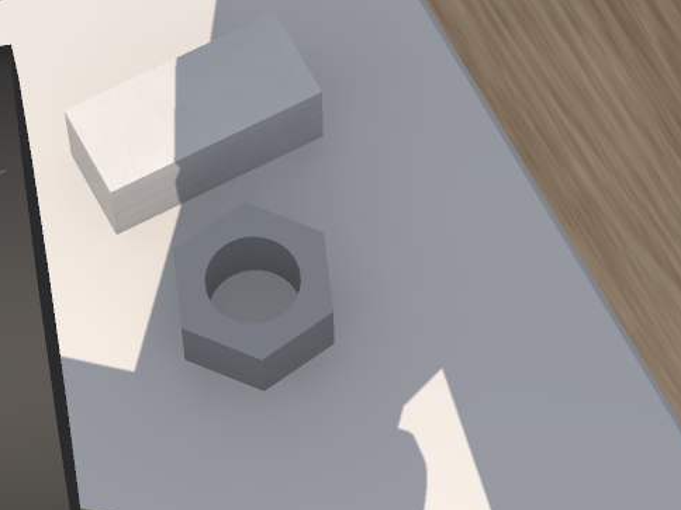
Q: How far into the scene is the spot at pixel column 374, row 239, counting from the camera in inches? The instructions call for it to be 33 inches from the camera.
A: About 41.3 inches.
